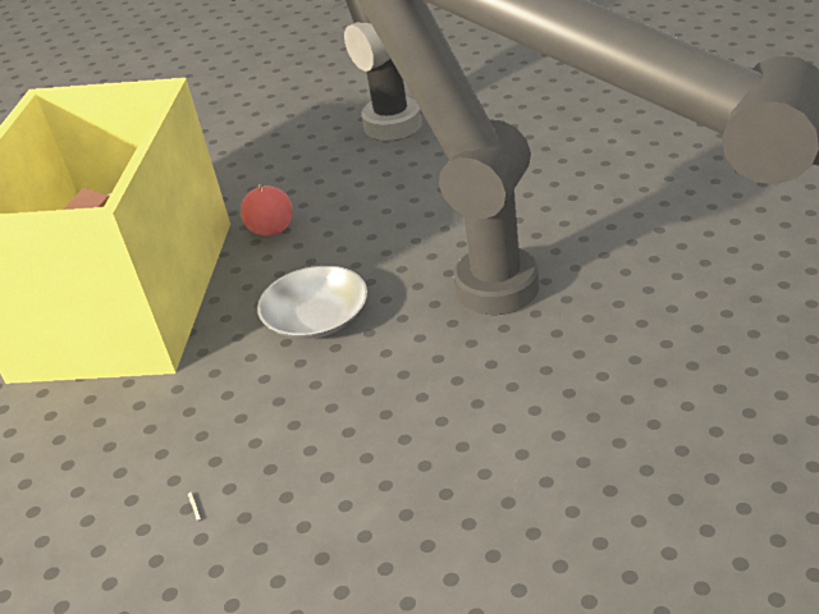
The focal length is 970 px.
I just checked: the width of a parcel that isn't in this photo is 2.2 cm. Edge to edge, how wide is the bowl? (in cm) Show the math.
Depth ≈ 116.3 cm
Edge pixels: (259, 315), (365, 289)
Apparent span = √((365 − 259)² + (315 − 289)²) = 109 px
Physical span = depth × apparent span / focal length = 116.3 × 109 / 970 = 13.1 cm
